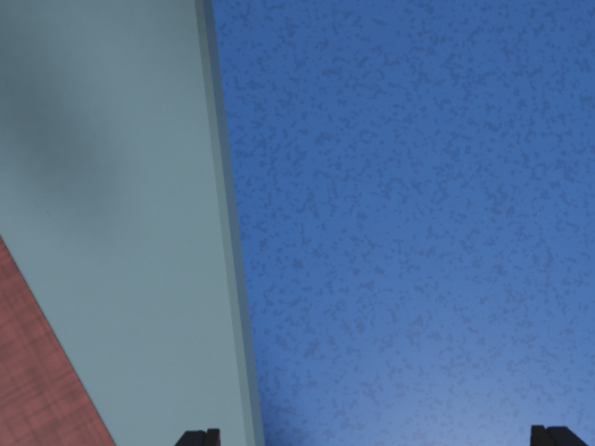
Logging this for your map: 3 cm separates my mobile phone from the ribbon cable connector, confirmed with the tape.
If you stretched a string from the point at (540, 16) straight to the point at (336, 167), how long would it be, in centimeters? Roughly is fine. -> Going straight from the point at (540, 16) to the point at (336, 167) covers 33 cm.
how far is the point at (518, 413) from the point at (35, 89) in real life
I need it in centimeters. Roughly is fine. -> A string stretched from the point at (35, 89) to the point at (518, 413) would measure 84 cm.
